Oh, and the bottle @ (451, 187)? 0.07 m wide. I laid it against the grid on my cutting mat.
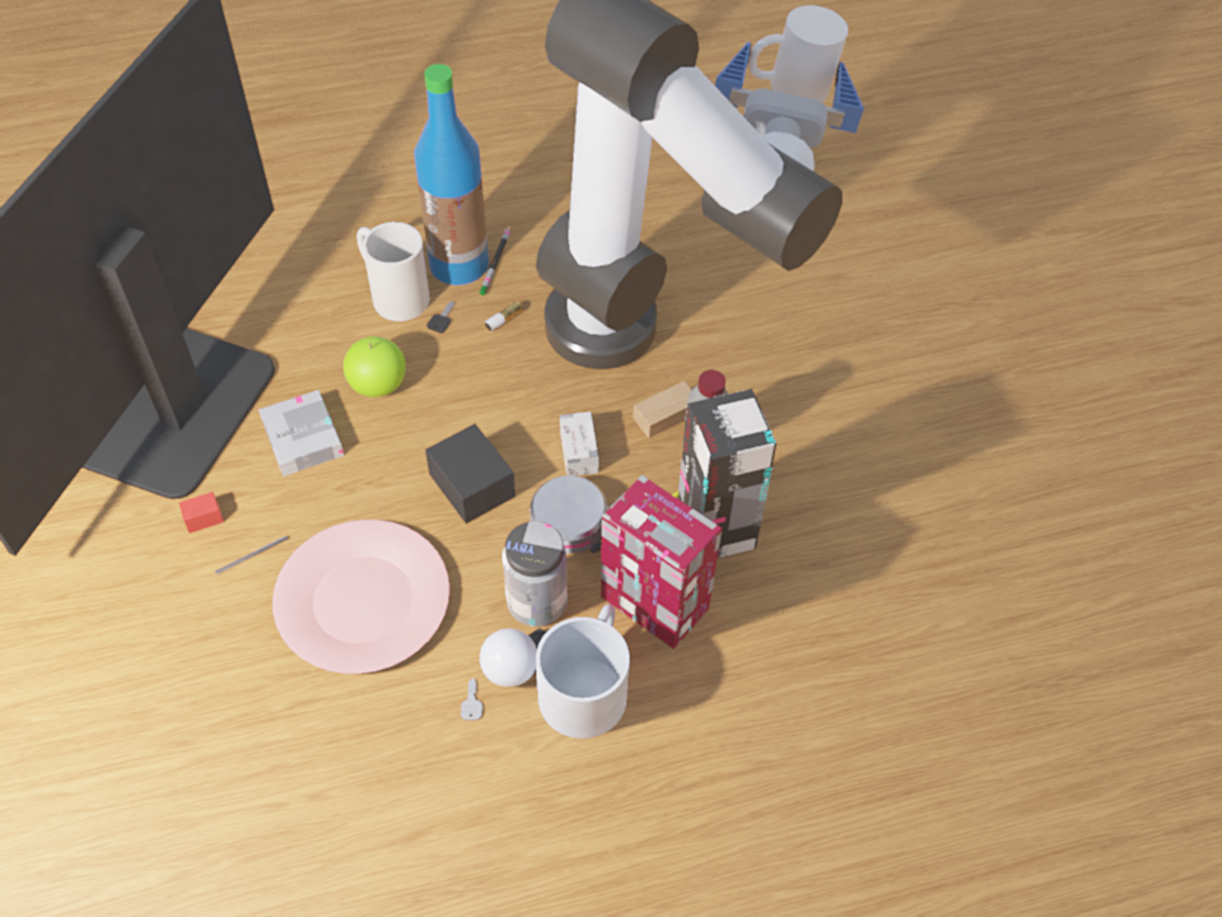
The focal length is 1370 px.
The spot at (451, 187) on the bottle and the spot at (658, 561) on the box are 0.53 m apart.
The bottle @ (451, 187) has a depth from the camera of 1.54 m.
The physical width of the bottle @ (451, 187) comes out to 0.07 m.
